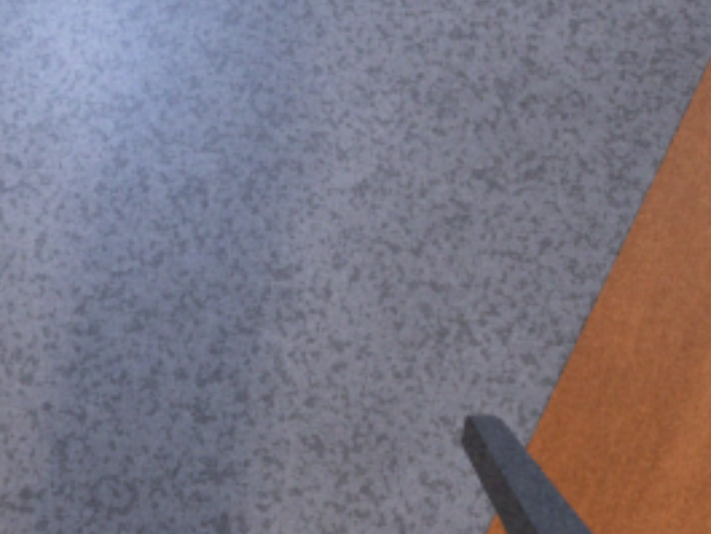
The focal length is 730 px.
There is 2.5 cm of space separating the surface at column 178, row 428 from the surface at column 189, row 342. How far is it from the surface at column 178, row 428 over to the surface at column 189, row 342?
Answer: Straight line: 2.5 cm.
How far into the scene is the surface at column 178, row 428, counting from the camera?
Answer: It's 21.9 cm away.
